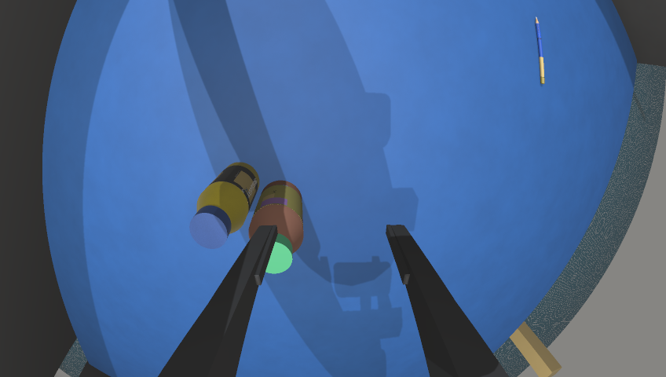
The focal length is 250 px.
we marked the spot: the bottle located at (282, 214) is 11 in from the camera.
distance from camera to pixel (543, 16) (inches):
12.7
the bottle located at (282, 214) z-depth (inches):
11
